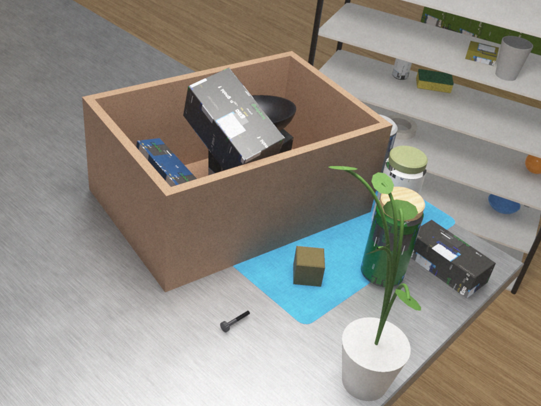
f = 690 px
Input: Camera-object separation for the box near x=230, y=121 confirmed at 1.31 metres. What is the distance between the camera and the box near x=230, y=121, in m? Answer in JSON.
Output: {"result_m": 1.31}
